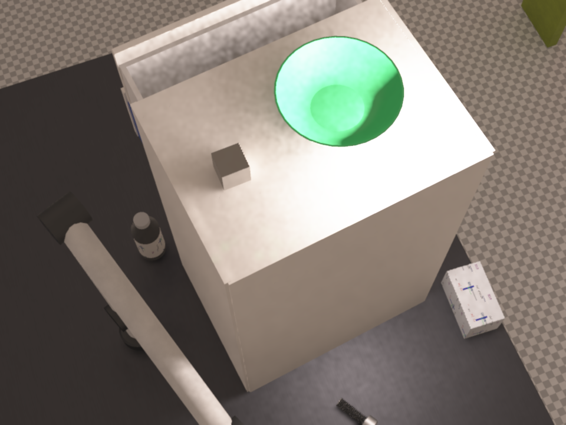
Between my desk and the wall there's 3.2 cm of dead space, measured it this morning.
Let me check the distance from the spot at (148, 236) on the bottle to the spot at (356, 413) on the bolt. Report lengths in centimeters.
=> 51.8 cm
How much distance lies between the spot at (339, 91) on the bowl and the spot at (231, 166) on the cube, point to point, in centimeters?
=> 19.8 cm
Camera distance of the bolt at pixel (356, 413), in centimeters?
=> 156.6 cm
